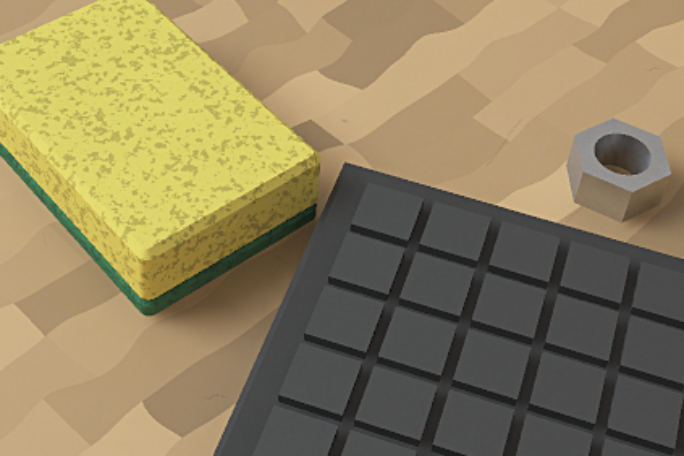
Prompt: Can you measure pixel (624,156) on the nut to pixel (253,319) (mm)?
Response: 125

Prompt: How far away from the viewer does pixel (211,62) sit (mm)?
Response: 373

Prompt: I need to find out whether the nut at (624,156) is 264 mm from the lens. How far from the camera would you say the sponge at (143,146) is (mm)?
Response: 349

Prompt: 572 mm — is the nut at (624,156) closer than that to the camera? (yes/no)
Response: Yes.

